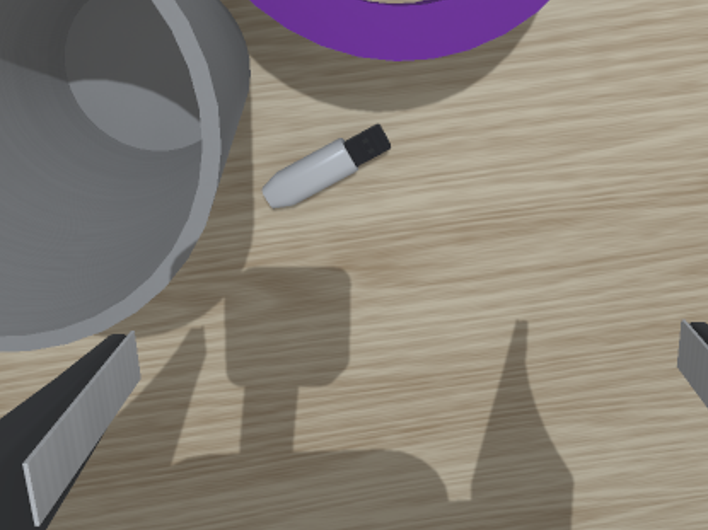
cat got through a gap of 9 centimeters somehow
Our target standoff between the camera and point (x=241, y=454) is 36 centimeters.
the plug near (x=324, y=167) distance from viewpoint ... 21.5 centimeters
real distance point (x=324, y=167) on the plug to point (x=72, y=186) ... 6.8 centimeters
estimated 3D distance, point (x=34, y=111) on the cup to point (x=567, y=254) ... 16.3 centimeters
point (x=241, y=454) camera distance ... 26.3 centimeters
